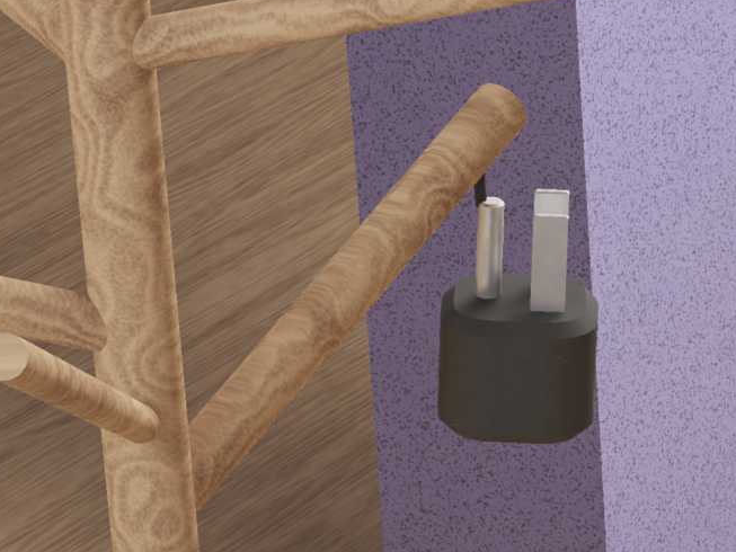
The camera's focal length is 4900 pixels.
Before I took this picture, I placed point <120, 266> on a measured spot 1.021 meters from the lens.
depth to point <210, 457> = 1.055 meters
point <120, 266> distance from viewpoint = 1.021 meters
